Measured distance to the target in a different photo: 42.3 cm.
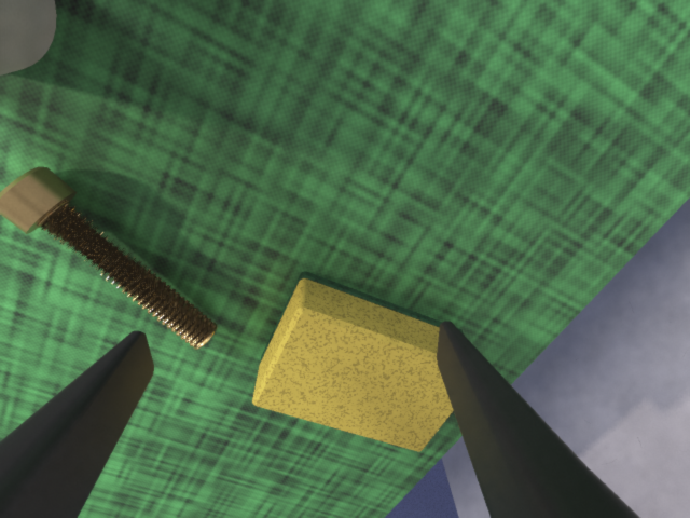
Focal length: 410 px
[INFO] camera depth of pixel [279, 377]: 18.6 cm
